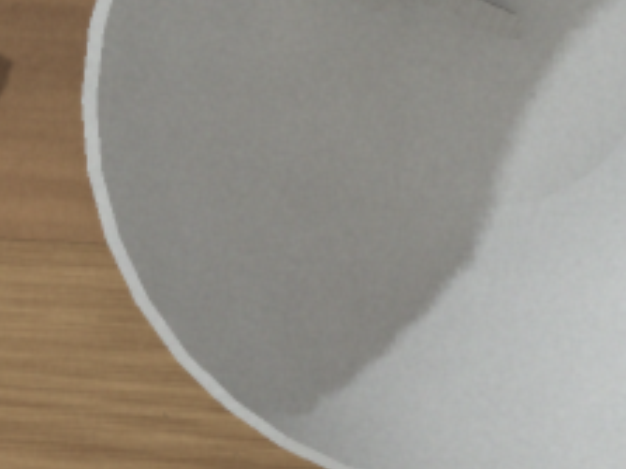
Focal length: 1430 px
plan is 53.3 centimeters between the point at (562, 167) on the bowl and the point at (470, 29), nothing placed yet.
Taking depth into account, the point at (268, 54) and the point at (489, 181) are 6.6 centimeters apart.
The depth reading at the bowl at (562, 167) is 36.2 centimeters.
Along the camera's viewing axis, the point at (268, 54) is 34.8 centimeters out.
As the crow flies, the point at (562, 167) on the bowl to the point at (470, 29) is 4.4 centimeters.
